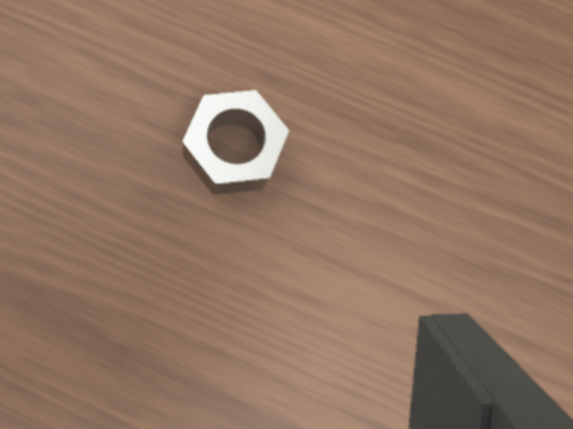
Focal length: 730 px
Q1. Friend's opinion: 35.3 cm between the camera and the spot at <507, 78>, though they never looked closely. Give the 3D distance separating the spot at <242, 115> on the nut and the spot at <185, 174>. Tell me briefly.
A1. ~3 cm

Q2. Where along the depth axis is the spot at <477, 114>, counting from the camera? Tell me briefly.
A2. Approximately 28.5 cm.

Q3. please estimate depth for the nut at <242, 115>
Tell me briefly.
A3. It's 26 cm away.

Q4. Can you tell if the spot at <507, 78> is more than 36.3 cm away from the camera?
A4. no

